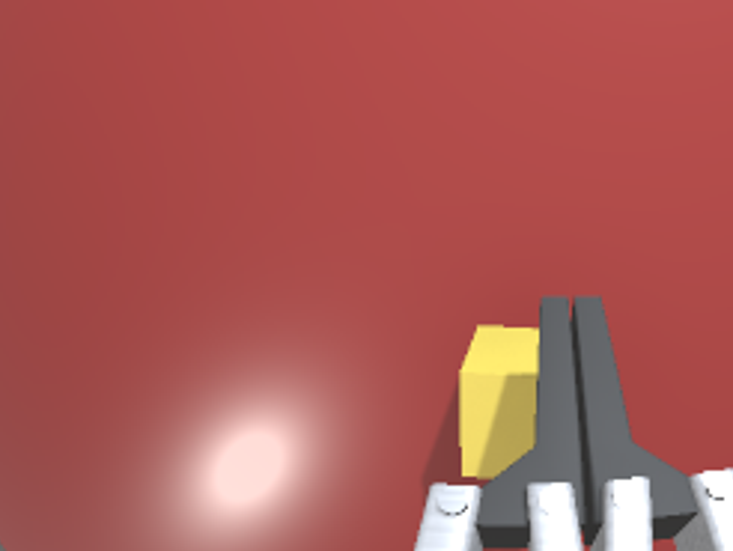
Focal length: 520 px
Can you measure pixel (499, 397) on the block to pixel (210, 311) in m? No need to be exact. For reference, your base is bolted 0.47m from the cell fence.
Close to 0.11m.
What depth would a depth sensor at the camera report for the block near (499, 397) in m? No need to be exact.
0.12m from the camera.
